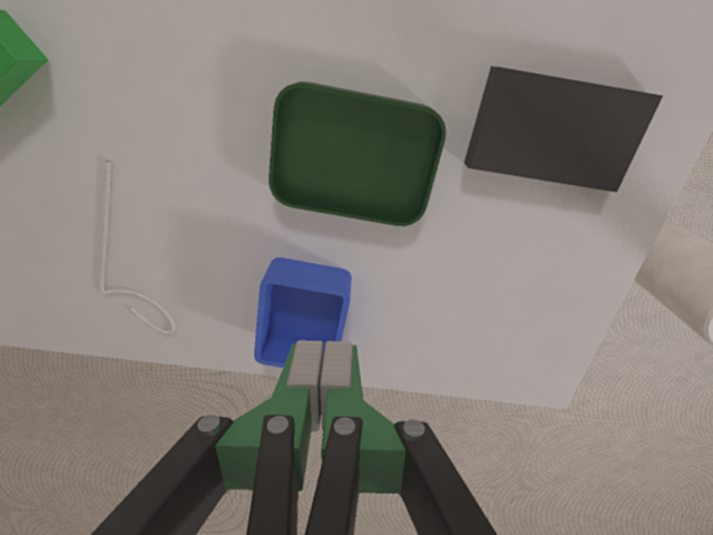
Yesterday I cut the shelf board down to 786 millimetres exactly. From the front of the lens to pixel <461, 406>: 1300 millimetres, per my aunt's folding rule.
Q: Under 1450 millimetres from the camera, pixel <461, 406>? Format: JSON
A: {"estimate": true}
